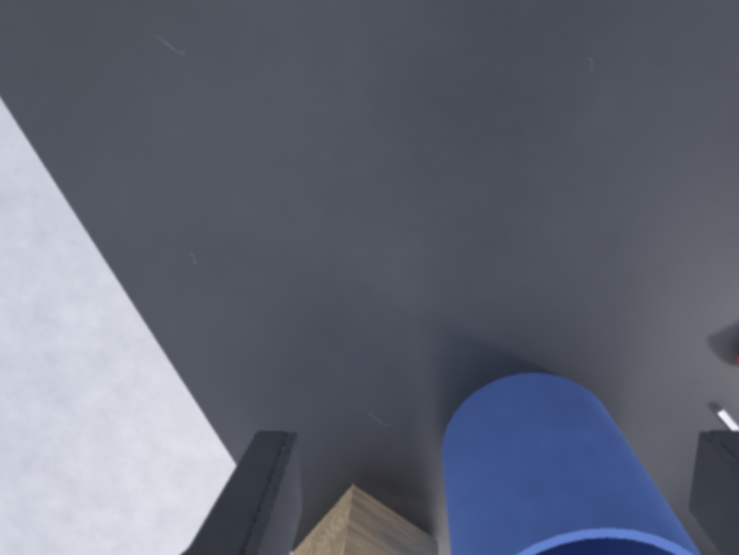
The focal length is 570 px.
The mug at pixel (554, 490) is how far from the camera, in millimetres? 179 millimetres
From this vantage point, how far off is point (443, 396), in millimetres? 259 millimetres
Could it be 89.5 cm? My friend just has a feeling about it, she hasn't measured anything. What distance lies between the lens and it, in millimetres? 259 millimetres
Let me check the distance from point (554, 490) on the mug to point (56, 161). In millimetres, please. 226 millimetres
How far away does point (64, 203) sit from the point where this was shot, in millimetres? 1231 millimetres
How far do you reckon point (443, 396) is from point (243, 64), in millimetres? 165 millimetres
